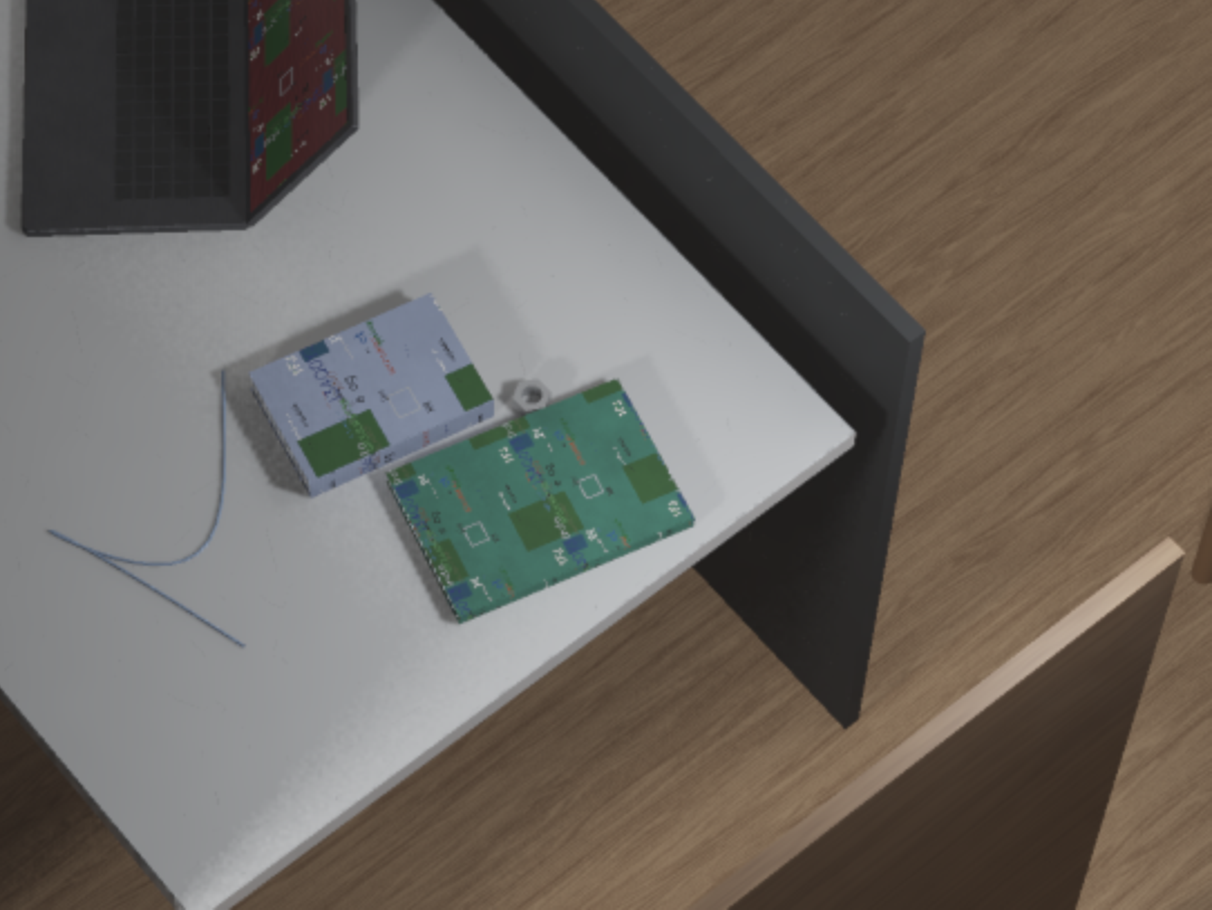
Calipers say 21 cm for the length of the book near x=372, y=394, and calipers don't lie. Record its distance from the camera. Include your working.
Real size = 21.0 cm (as stated)
Opposite edges: (277, 436), (465, 352)
Size in pixels = sqrt((465 - 277)^2 + (436 - 352)^2) = 206 px
Focal length: about 4260 px
Depth = focal length * real size / size in pixels = 4260 * 21.0 / 206 = 434.3 cm
